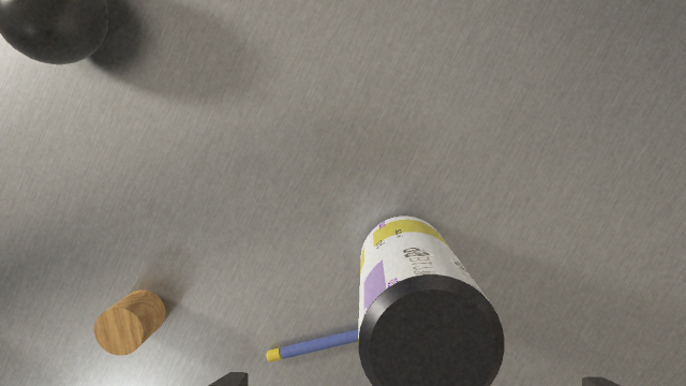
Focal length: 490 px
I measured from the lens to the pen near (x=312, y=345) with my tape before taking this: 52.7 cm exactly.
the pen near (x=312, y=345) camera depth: 52.7 cm
